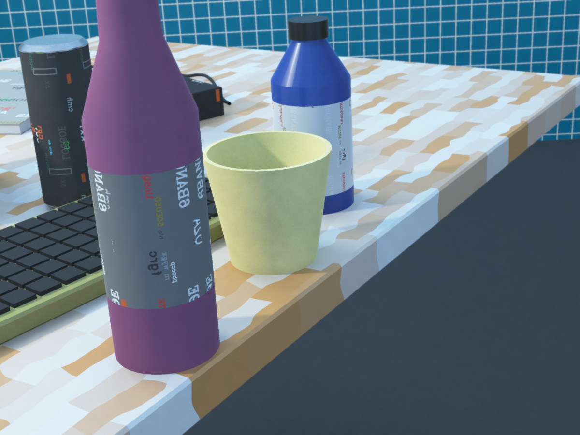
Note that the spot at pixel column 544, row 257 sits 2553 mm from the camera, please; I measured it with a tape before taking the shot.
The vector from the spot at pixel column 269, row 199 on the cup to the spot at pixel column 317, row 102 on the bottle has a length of 140 mm.
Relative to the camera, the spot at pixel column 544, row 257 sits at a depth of 2553 mm.
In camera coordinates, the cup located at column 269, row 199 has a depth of 658 mm.
